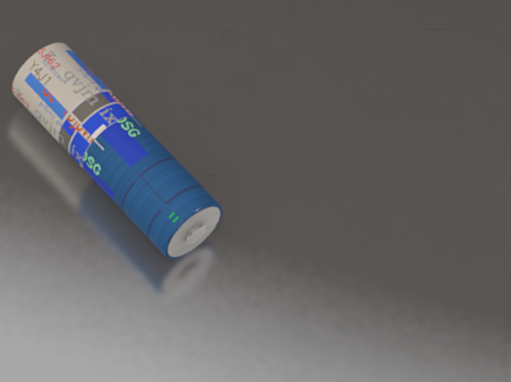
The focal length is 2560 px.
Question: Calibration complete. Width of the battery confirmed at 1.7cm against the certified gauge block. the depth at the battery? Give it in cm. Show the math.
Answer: Real span: about 1.7 cm (your figure)
Opposite edges: (89, 175), (142, 124)
Span in pixels = sqrt((142 - 89)^2 + (175 - 124)^2) = 74 px
Depth = focal length * real span / span in pixels = 2560 * 1.7 / 74 = 58.8 cm
